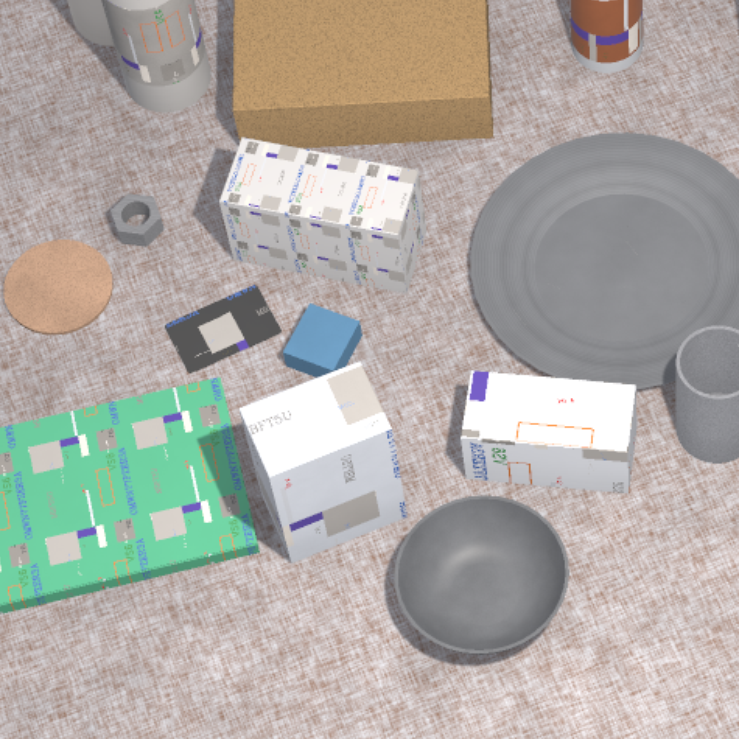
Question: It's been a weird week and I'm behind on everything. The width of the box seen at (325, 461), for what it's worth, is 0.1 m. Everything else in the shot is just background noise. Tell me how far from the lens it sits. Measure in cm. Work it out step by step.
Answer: Real span = 10.0 cm, as given
Edges: (260, 487), (392, 436)
Apparent span = √((392 − 260)² + (487 − 436)²) = 142 px
Focal length ≈ 2940 px
Distance from the camera = focal length × real span / apparent span = 2940 × 10.0 / 142 = 207.0 cm
